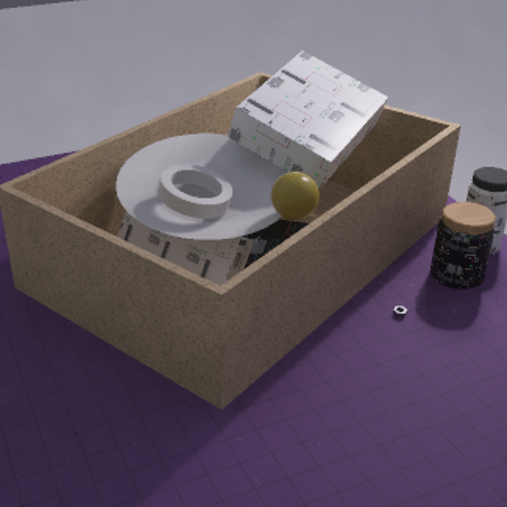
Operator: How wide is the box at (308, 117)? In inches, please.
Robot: 6.8 inches
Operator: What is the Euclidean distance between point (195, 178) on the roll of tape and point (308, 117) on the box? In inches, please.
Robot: 7.8 inches
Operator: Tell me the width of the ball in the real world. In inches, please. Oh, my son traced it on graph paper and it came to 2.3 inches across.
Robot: 2.3 inches
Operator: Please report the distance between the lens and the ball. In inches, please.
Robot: 37.1 inches
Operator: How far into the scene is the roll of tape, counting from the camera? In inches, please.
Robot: 41.1 inches
